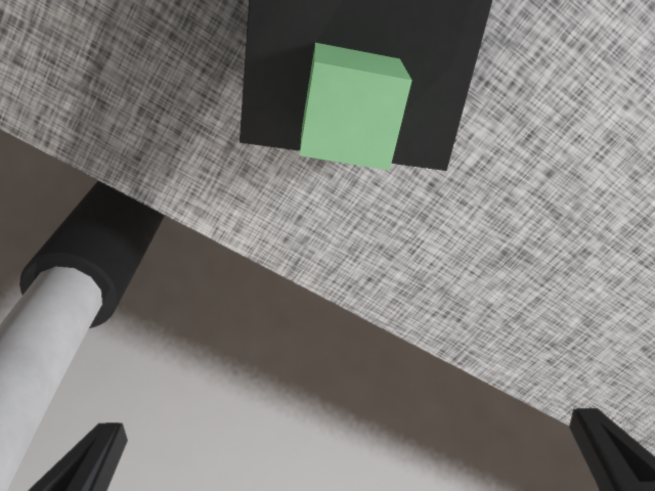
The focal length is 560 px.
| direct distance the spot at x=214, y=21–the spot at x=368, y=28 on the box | 5.7 in |
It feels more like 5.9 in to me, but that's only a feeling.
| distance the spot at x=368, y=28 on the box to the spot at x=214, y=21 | 5.7 in |
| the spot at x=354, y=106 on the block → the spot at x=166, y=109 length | 8.4 in |
